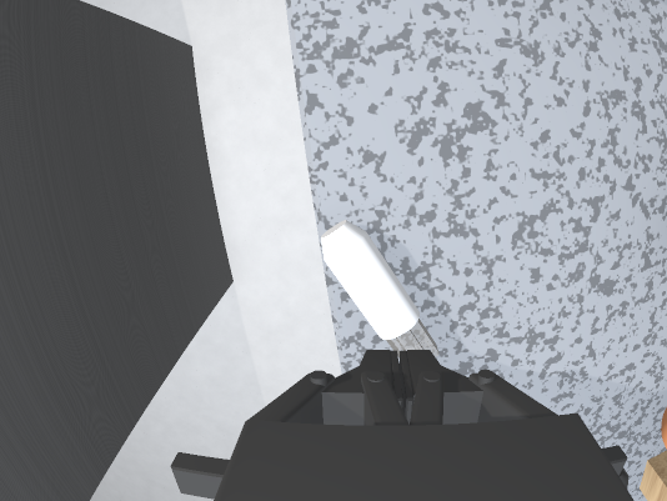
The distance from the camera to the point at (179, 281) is 72.9 centimeters.
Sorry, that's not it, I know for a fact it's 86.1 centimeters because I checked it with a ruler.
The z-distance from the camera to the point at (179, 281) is 86.1 centimeters.
